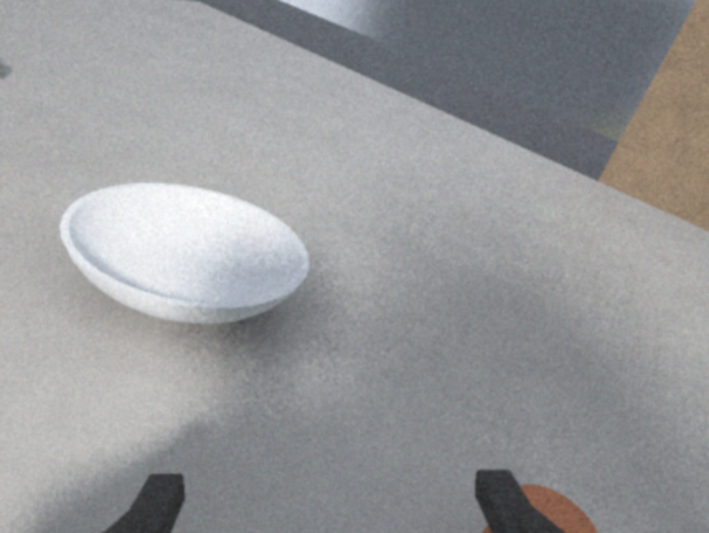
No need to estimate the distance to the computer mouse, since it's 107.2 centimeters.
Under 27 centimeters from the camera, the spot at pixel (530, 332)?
nope
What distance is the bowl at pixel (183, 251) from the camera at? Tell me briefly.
That's 28.9 centimeters.
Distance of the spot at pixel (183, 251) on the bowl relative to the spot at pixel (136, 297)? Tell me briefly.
7.6 centimeters
